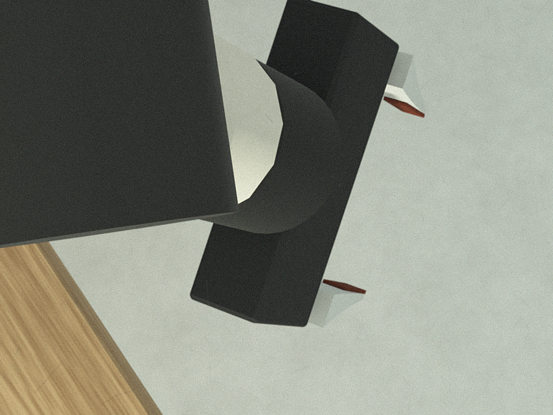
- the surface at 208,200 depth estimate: 30.6 cm
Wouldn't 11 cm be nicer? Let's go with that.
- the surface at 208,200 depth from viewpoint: 30.6 cm
